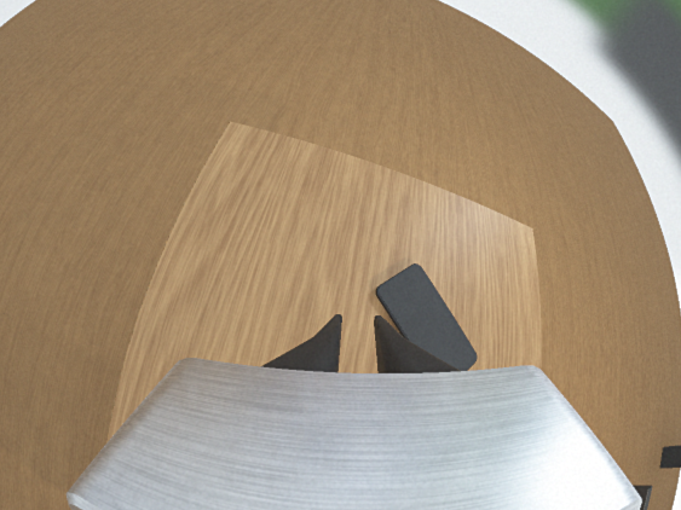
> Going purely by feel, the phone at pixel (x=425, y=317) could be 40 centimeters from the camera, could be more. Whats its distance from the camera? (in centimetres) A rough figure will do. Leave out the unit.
35
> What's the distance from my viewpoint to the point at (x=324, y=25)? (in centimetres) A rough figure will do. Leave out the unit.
178
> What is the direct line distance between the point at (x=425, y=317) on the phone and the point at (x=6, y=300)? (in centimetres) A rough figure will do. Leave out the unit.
144
